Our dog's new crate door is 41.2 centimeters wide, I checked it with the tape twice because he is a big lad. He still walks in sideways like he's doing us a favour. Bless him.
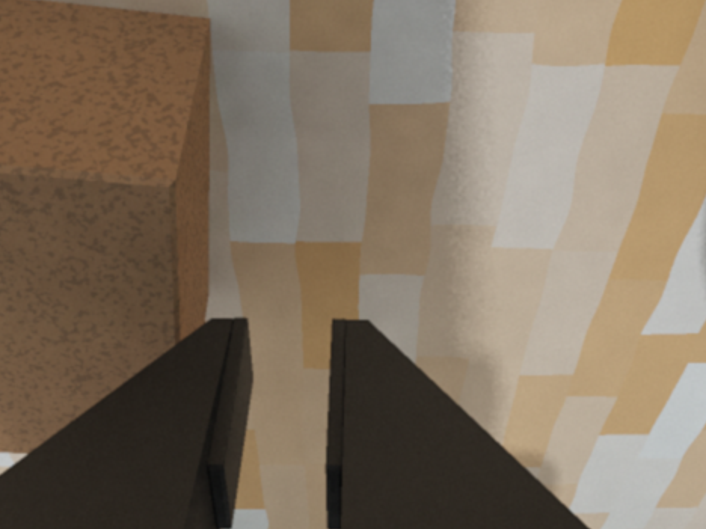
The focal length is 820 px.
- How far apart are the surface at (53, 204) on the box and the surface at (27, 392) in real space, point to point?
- around 4.7 centimeters
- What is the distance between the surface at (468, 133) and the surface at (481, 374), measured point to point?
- around 8.2 centimeters
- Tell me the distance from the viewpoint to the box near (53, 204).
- around 11.3 centimeters
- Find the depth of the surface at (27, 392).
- around 14.6 centimeters
